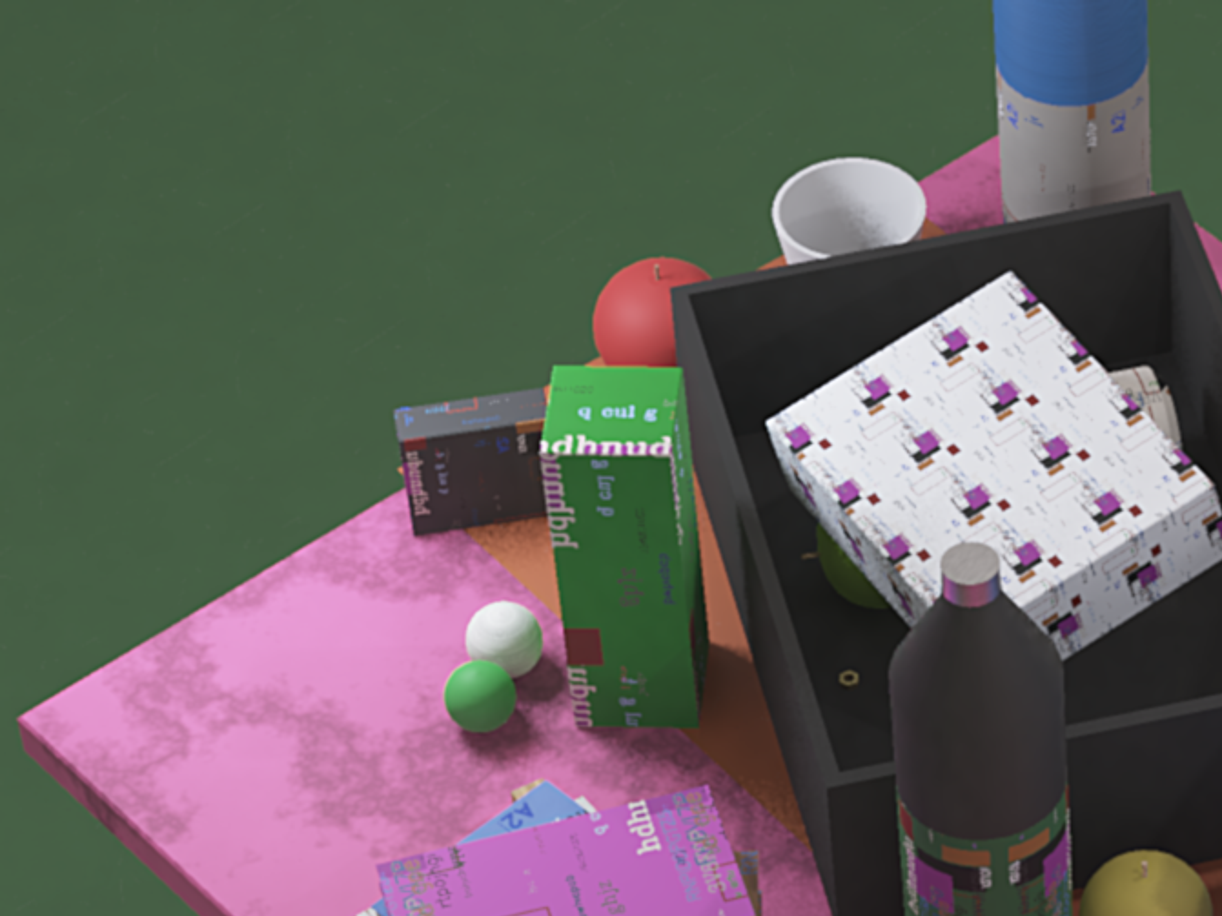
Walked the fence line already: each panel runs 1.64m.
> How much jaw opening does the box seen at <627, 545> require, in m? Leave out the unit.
0.08
